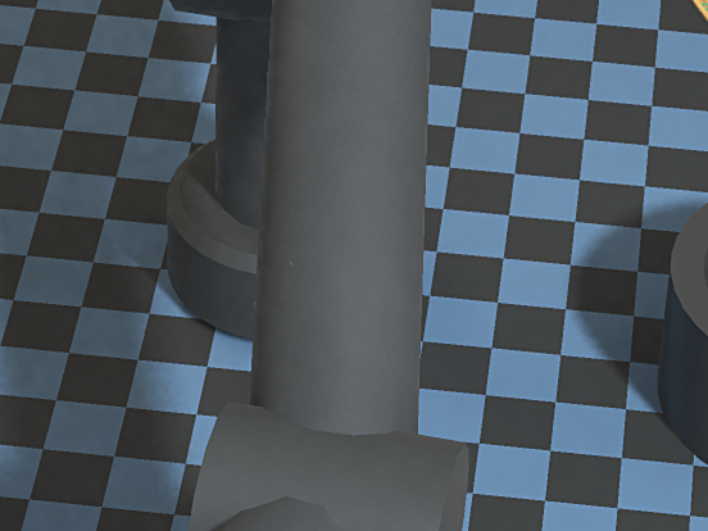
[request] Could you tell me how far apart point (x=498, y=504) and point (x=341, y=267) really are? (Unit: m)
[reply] 0.17m.
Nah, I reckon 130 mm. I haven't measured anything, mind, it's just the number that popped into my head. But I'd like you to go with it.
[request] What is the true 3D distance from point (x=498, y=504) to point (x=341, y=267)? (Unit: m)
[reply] 0.17m.
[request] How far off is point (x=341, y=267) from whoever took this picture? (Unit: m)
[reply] 0.892m.
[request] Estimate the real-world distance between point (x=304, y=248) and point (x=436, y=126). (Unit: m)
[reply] 0.284m.
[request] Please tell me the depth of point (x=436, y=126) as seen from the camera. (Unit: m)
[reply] 1.175m.
